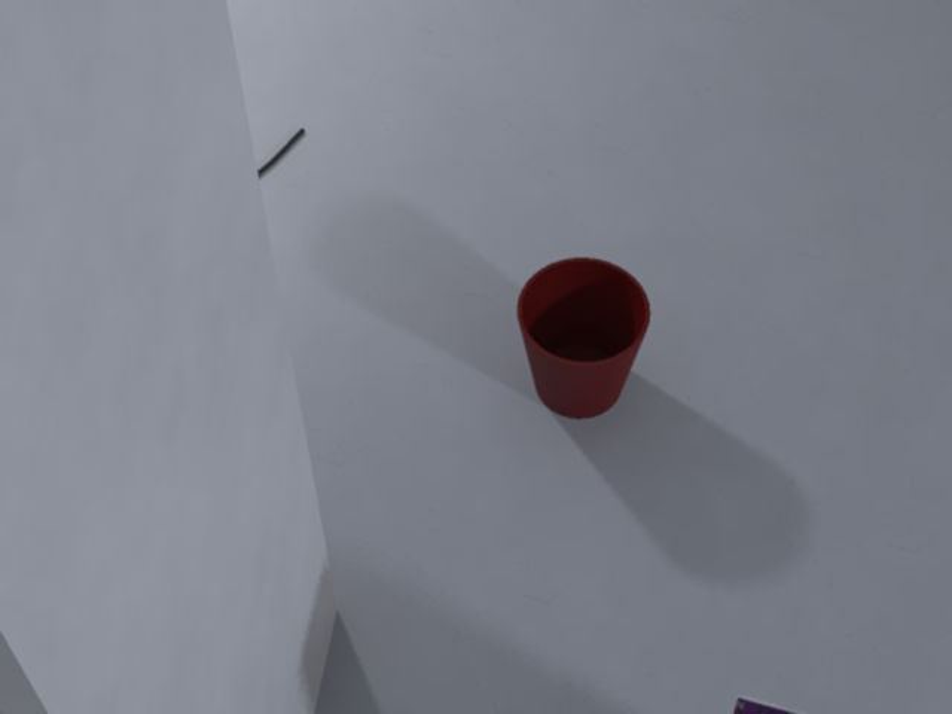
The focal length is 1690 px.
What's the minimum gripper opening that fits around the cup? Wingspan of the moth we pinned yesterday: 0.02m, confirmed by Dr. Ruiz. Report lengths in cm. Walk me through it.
Distance from the camera ≈ 114.6 cm
Endpoints: (516, 310), (634, 359)
Apparent size = √((634 − 516)² + (359 − 310)²) = 128 px
Physical size = distance from the camera × apparent size / focal length = 114.6 × 128 / 1690 = 8.7 cm
